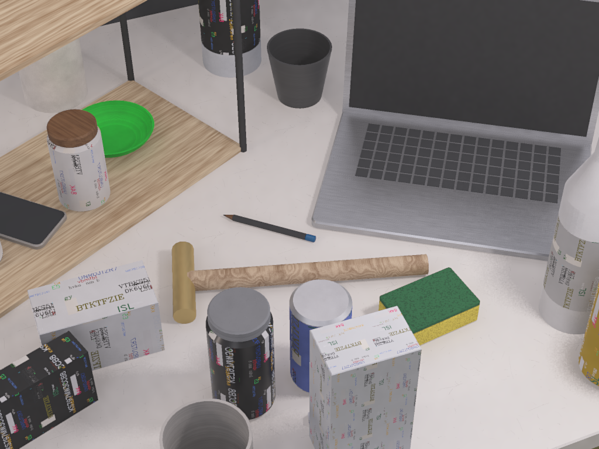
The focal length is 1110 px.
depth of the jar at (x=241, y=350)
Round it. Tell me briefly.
Somewhere near 1.1 m.

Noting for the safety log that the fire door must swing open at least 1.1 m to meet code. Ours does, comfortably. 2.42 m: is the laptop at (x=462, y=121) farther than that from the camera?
nope

